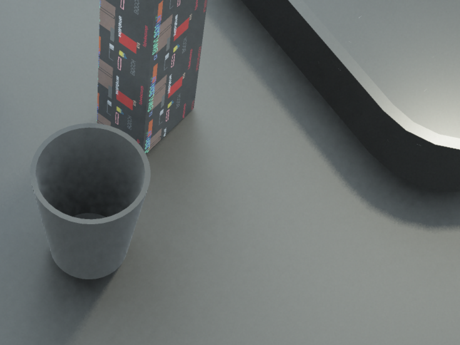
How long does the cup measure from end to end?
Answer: 8.9 cm
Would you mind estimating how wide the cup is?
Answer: 6.1 cm
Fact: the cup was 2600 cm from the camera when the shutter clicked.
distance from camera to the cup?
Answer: Roughly 81.7 cm. The 2600 cm figure must have the wrong number or unit.
